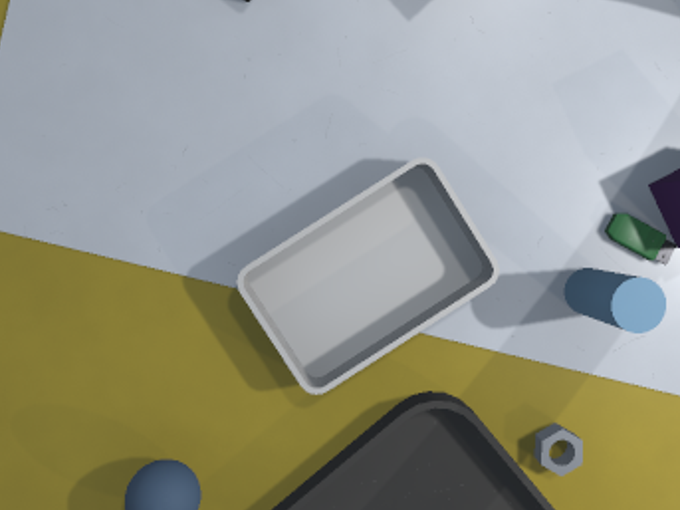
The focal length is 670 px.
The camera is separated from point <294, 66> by 406 millimeters.
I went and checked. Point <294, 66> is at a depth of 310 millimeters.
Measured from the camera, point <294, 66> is 310 millimeters away.
